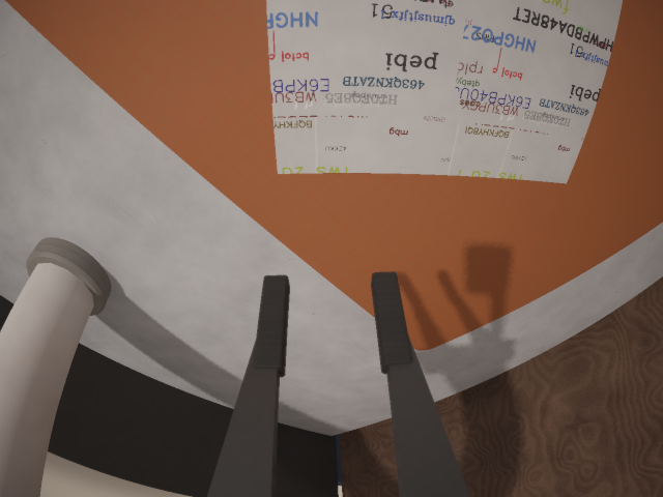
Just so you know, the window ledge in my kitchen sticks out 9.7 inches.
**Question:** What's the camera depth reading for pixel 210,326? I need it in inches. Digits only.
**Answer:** 12.6

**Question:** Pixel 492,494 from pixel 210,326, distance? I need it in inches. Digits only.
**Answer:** 18.1

